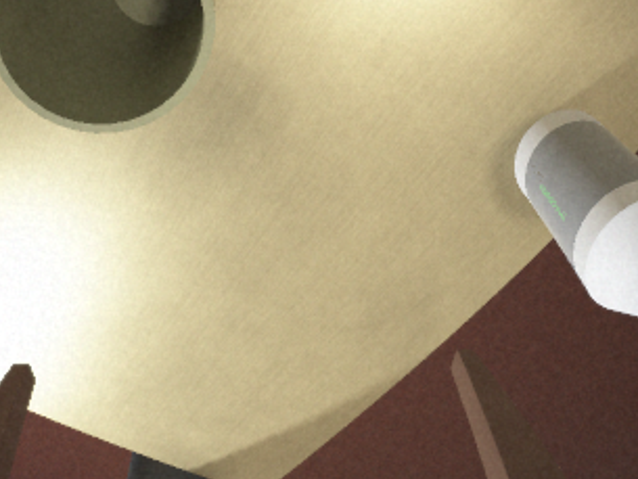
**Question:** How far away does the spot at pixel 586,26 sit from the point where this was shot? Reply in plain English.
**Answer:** That's 240 millimetres.

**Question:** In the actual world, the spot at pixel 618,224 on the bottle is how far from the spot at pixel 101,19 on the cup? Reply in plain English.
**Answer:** Roughly 217 millimetres.

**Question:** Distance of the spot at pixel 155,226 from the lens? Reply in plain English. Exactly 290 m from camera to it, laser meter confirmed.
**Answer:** That 290 m doesn't fit this picture. I'd estimate 290 millimetres.

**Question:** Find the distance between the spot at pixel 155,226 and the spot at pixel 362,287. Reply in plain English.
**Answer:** That's roughly 123 millimetres.

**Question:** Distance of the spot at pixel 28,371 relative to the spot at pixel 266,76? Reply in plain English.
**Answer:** 186 millimetres

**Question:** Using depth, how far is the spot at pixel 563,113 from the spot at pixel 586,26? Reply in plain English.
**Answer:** Close to 47 millimetres.

